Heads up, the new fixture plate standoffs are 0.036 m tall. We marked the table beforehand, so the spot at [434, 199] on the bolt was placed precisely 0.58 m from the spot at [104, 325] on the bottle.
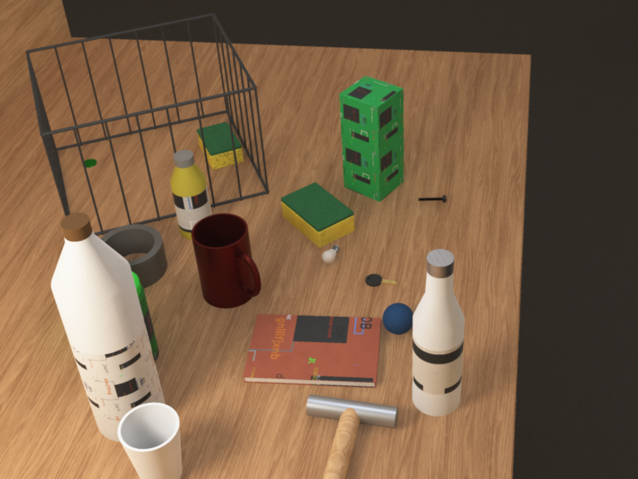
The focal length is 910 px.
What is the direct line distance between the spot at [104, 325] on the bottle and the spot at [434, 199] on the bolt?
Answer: It comes to 0.58 m.
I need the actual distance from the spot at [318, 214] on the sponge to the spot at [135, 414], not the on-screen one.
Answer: It comes to 0.423 m.
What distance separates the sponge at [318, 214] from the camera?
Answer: The camera is 1.257 m from the sponge at [318, 214].
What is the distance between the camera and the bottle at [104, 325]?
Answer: Depth: 0.901 m.
